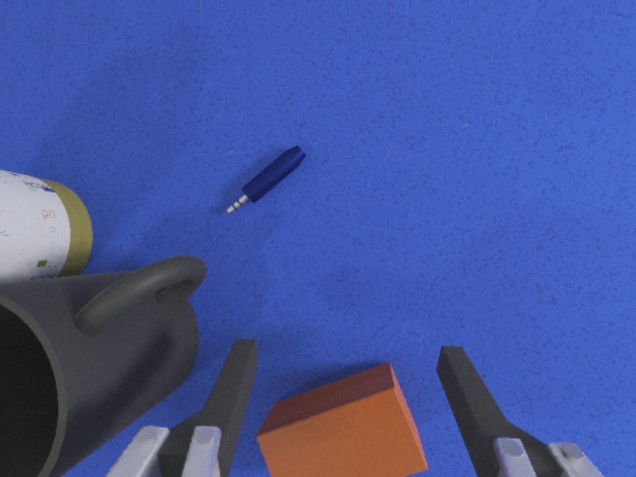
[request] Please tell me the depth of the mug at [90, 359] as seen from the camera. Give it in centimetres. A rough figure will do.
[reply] 11 cm
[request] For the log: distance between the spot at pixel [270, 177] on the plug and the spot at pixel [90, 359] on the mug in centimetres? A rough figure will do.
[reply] 11 cm
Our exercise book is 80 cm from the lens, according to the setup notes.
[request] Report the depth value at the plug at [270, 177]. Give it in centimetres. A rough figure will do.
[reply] 17 cm
